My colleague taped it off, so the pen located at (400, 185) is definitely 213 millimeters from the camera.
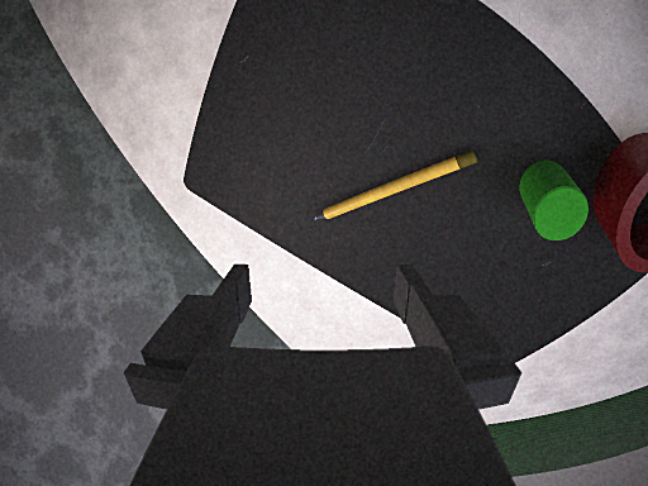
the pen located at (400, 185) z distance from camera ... 213 millimeters
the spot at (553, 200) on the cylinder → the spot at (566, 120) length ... 60 millimeters
